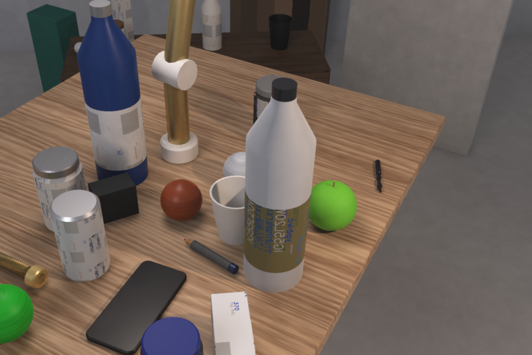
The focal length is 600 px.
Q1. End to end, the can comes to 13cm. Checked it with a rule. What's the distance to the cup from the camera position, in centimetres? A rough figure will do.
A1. 86cm

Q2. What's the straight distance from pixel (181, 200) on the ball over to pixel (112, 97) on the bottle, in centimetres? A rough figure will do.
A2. 19cm

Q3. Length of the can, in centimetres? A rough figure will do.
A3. 13cm

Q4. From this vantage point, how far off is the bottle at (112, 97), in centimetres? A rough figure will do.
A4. 90cm

